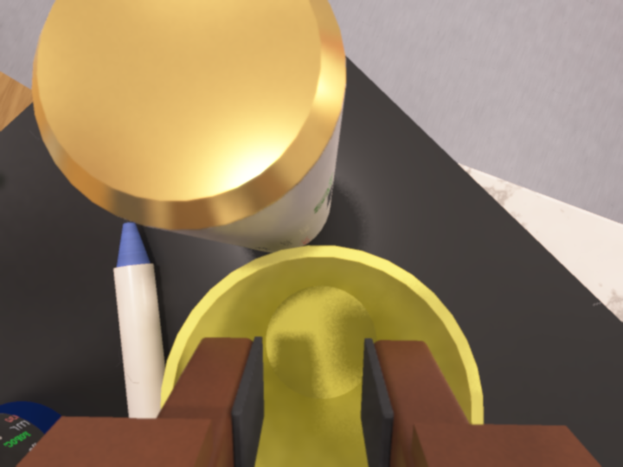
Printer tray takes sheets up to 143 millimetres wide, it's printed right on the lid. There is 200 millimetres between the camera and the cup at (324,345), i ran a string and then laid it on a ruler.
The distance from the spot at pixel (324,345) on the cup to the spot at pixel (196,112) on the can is 161 millimetres.
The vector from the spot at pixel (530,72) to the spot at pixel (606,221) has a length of 883 millimetres.
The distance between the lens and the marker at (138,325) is 190 millimetres.
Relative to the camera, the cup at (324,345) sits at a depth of 200 millimetres.
